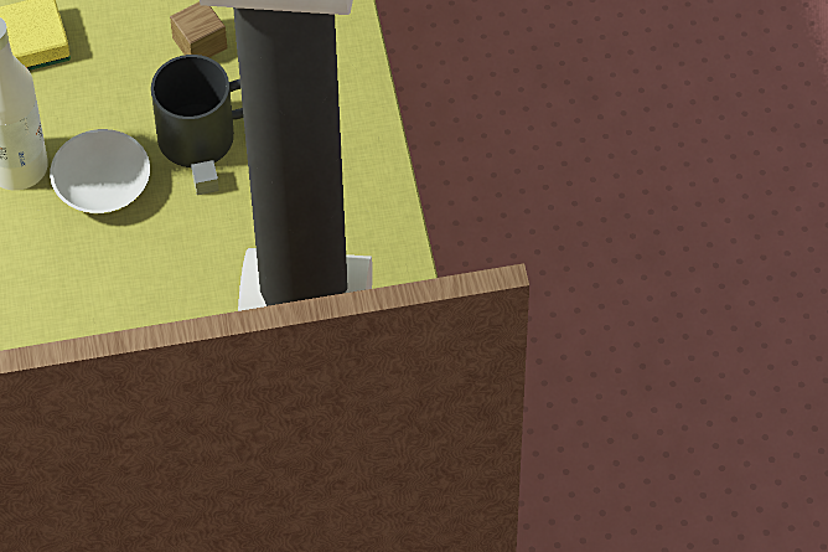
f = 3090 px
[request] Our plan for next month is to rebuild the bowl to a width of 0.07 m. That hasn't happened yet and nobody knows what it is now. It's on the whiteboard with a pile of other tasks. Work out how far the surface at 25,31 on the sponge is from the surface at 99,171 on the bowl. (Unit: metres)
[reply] 0.17 m
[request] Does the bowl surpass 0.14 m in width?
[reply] no
